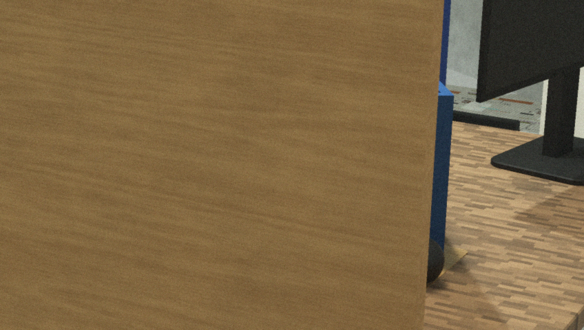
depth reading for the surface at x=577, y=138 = 2.24 m
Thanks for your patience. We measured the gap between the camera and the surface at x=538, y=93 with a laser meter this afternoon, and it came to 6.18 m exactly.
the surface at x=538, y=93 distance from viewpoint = 6.18 m
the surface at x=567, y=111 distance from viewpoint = 2.12 m
